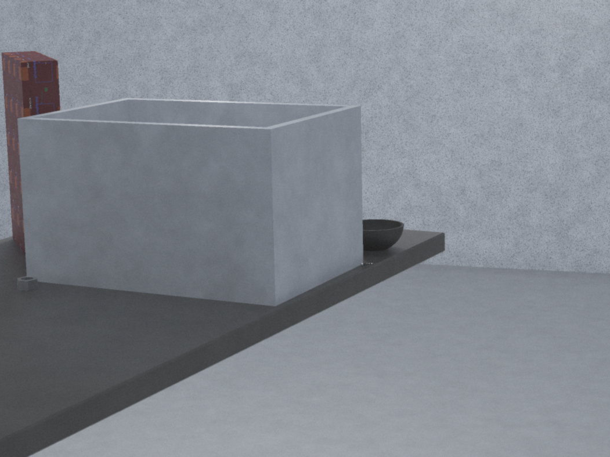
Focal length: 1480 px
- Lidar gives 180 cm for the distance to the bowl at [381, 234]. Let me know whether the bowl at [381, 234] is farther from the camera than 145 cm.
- yes
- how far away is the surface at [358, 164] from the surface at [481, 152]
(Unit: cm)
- It comes to 273 cm.
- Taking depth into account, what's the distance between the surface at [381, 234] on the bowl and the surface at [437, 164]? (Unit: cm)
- 268 cm
